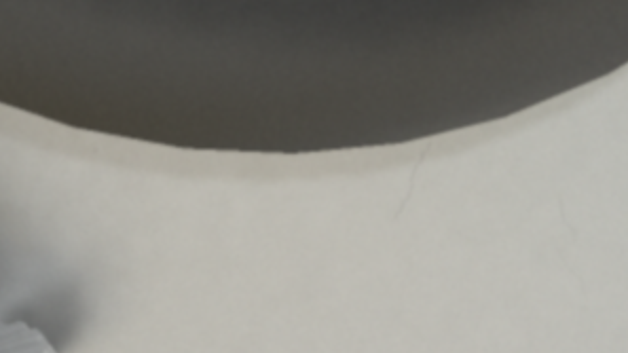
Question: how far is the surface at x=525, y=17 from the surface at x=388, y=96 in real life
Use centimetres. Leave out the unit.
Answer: 2.6

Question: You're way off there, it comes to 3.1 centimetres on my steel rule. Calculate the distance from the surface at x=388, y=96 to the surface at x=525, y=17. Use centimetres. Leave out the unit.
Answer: 3.1

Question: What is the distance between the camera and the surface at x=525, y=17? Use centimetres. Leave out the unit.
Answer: 23.3

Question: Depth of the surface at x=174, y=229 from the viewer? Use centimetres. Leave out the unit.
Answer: 28.7

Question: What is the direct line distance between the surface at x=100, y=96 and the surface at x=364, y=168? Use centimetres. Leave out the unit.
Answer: 6.2

